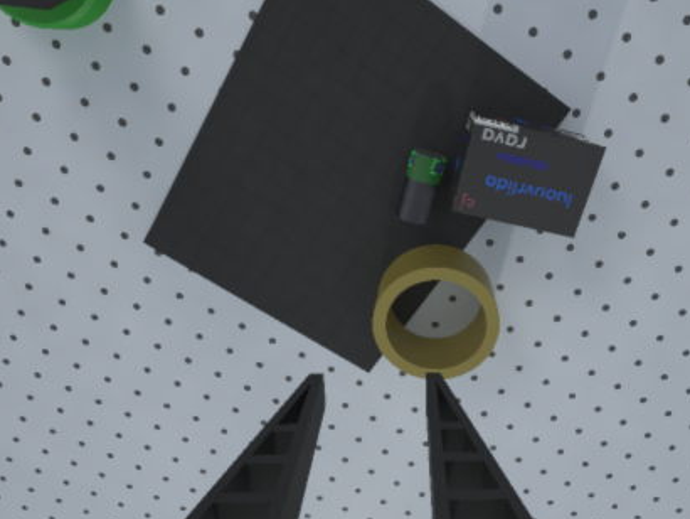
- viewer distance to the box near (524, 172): 32 cm
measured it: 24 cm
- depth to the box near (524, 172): 24 cm
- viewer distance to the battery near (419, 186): 27 cm
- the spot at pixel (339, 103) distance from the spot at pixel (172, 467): 29 cm
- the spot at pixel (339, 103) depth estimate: 28 cm
